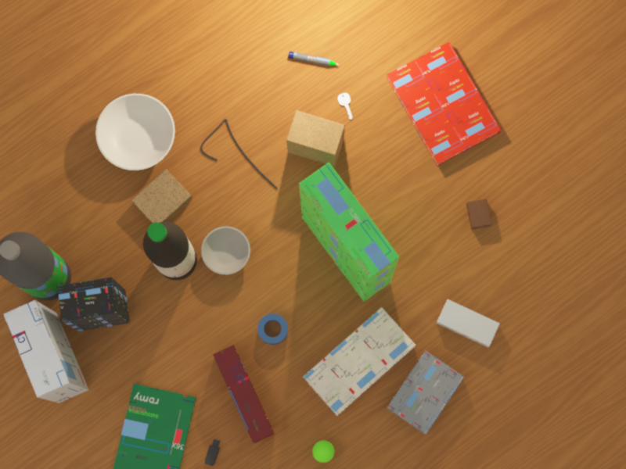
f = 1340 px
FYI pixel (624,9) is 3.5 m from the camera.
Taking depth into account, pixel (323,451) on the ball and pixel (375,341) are 0.3 m apart.
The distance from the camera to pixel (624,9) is 3.5 m.
